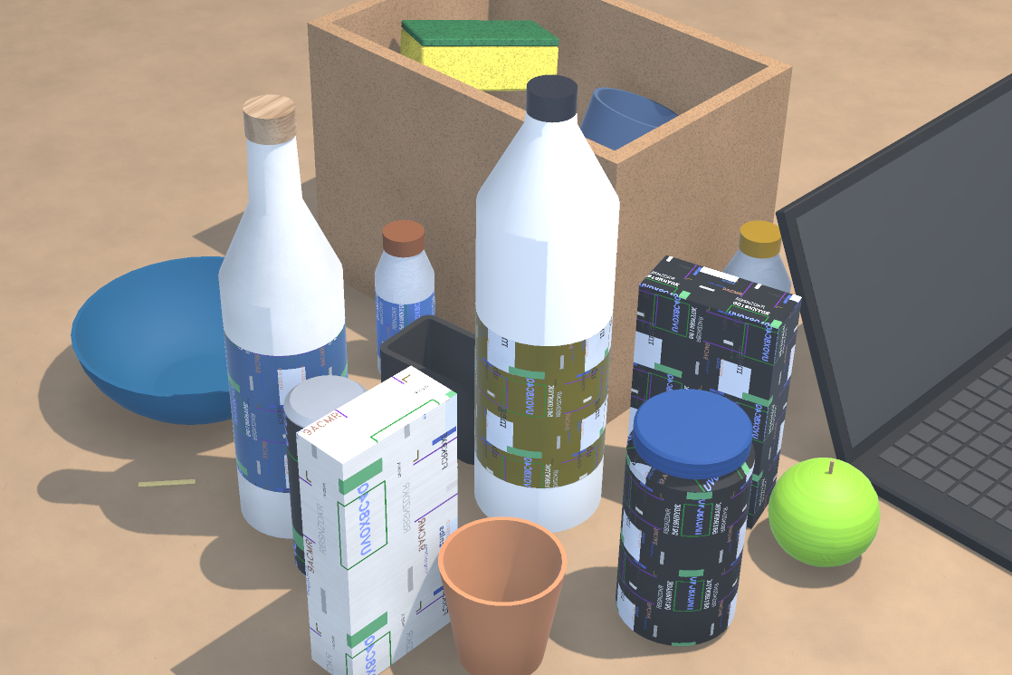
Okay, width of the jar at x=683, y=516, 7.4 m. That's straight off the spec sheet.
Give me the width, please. Roughly 7.4 cm. The 7.4 m figure must have the wrong number or unit.
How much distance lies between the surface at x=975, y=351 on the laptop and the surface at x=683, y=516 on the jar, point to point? Estimated: 39.5 cm.
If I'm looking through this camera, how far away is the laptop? About 128.1 cm.
